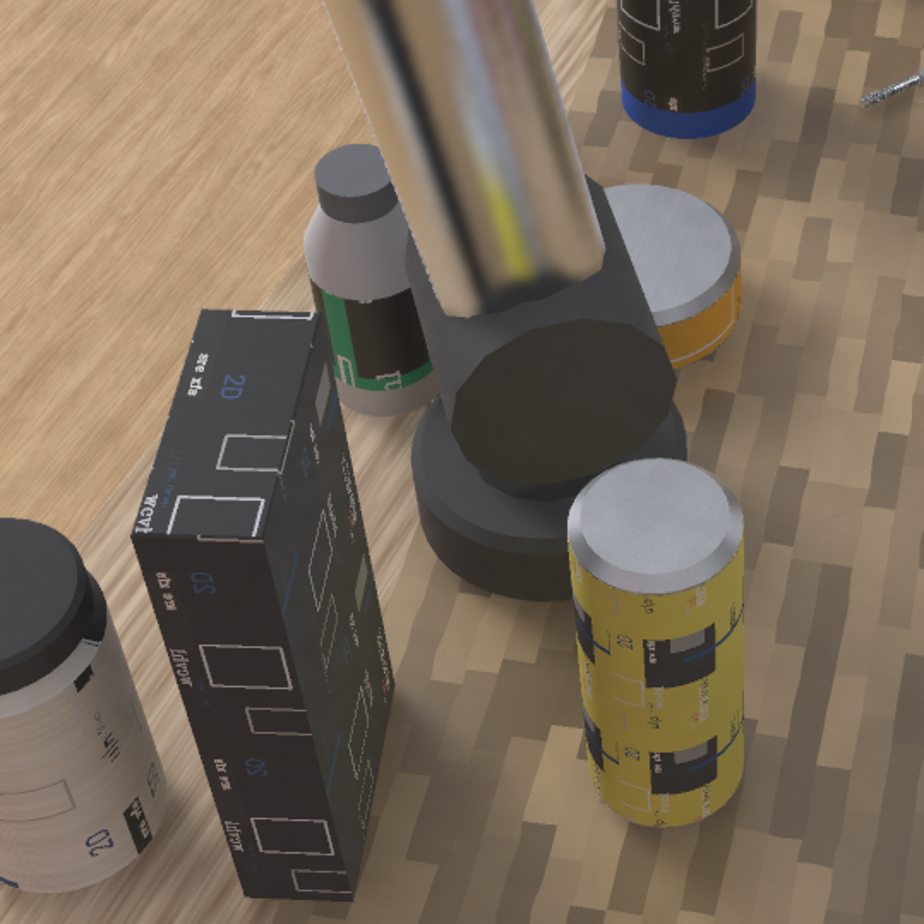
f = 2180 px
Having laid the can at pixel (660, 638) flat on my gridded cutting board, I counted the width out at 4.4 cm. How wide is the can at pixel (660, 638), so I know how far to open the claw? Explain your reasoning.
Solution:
True span = 4.4 cm (from the question)
Answer: 4.4 cm
